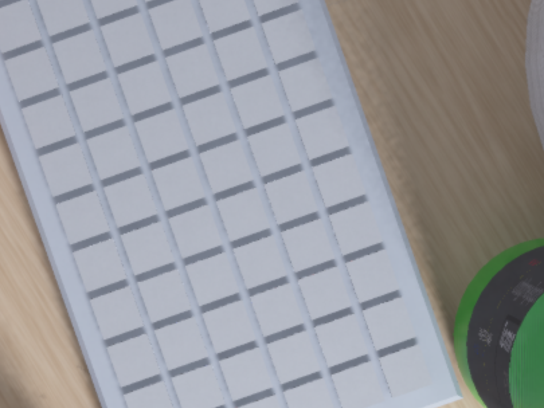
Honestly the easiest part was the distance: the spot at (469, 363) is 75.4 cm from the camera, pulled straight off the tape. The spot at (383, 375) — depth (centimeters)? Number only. 78
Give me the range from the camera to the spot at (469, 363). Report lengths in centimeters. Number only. 75.4
